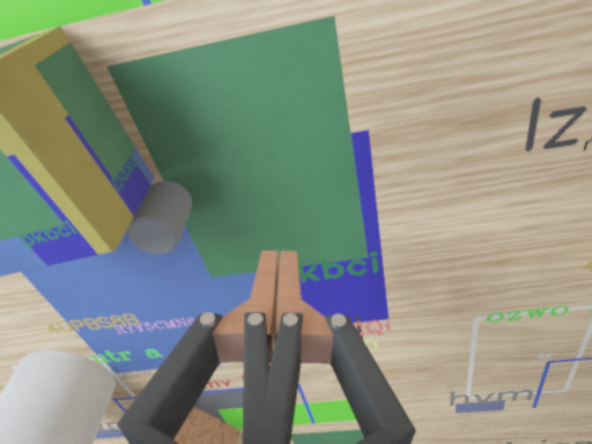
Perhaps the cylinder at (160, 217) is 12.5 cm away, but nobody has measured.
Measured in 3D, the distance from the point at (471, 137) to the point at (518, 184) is 3.7 cm.
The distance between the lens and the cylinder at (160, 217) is 17 cm.
